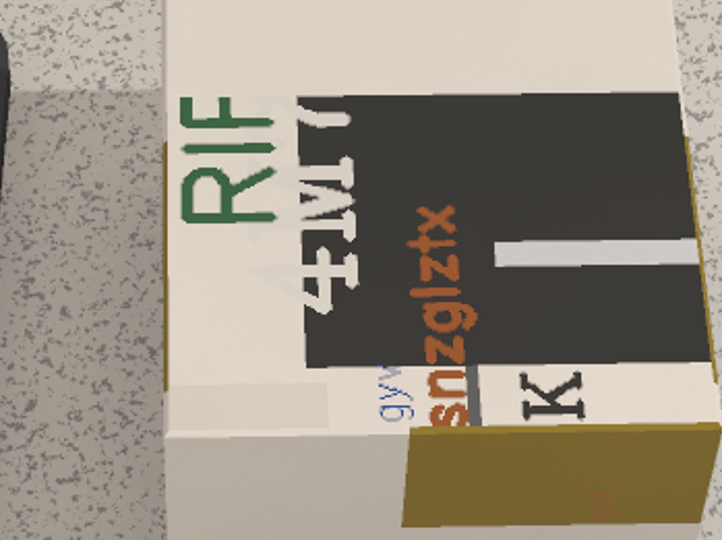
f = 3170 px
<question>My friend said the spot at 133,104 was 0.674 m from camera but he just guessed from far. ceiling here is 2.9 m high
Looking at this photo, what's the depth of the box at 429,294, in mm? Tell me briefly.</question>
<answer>Its depth is about 477 millimeters.</answer>
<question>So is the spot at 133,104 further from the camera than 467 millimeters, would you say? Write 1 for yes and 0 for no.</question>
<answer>1</answer>
